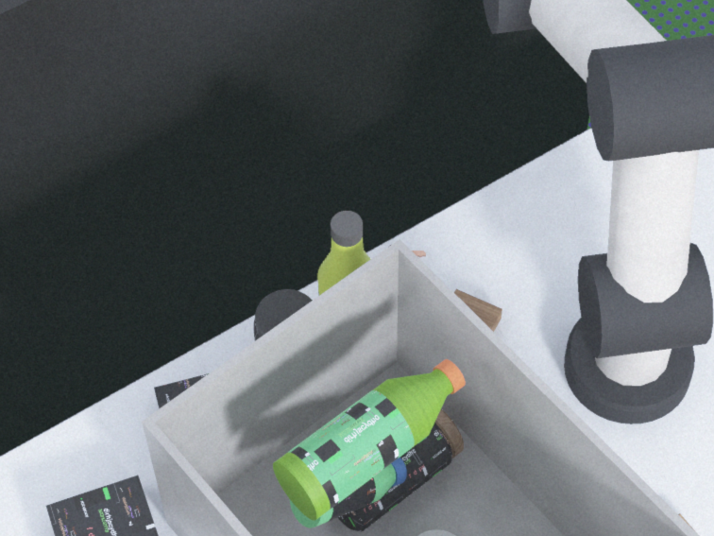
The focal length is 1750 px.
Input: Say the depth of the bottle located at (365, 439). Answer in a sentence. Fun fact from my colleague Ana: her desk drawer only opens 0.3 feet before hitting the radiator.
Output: Seen from the camera, the bottle located at (365, 439) lies at a depth of 5.1 feet.
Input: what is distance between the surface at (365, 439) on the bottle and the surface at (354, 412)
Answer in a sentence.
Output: The vector from the surface at (365, 439) on the bottle to the surface at (354, 412) has a length of 0.1 feet.
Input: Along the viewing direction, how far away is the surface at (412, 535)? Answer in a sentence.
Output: In camera coordinates, the surface at (412, 535) has a depth of 5.6 feet.
